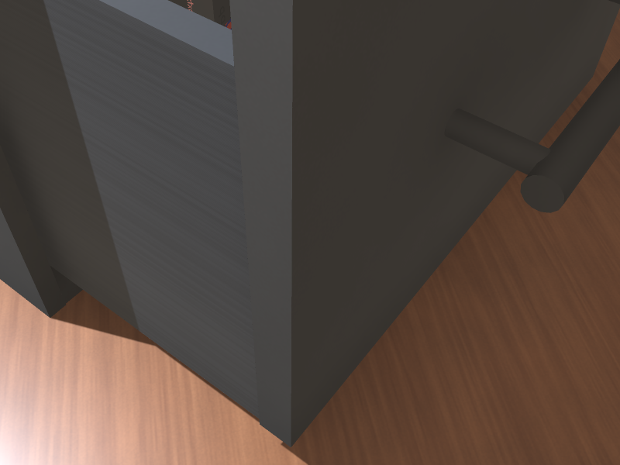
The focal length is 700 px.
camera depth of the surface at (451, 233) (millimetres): 244
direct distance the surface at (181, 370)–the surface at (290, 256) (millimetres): 108
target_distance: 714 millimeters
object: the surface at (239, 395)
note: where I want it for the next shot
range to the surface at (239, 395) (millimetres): 211
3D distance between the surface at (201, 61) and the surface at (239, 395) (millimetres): 120
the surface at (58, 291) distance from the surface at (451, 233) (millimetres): 138
